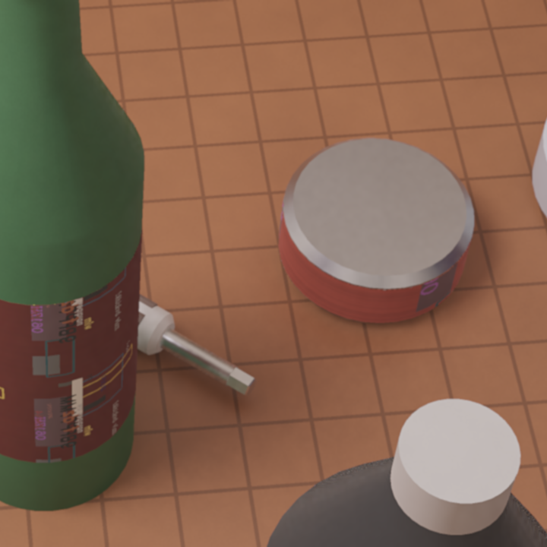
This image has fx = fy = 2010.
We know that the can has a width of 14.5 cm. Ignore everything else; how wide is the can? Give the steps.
True size = 14.5 cm (your figure)
There's nothing to calculate: the width is 14.5 cm.
